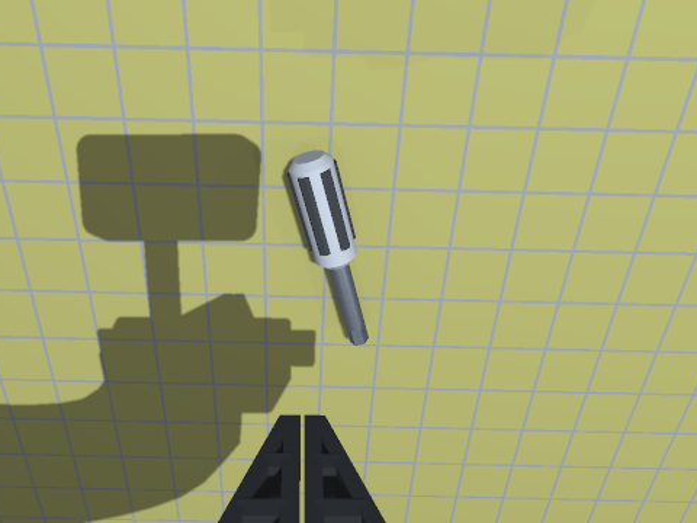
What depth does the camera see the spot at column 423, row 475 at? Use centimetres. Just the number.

36.5

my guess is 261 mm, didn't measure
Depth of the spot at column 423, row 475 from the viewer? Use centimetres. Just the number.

36.5

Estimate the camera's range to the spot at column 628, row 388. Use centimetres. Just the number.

33.6

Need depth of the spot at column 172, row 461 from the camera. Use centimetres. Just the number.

34.9

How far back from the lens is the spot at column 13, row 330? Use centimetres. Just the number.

29.6

